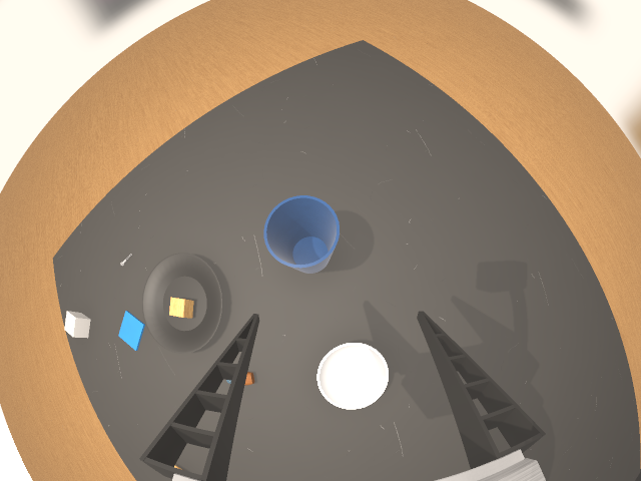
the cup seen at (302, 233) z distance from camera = 0.337 m
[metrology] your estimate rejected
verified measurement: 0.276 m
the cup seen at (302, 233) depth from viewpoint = 0.276 m
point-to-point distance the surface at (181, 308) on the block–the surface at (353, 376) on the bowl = 0.201 m
